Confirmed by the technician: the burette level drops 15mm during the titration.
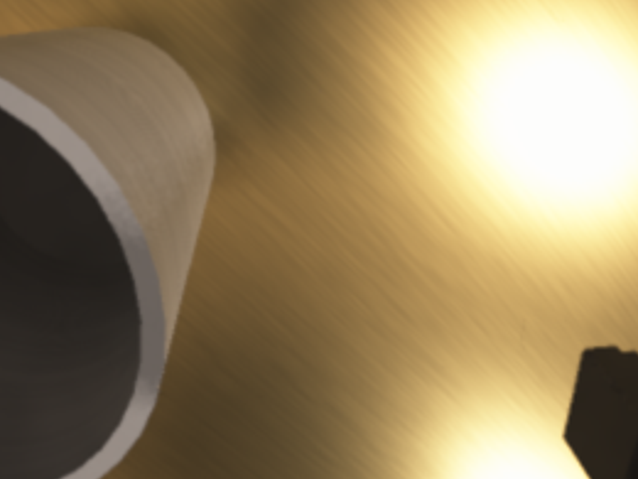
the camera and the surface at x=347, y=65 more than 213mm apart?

no

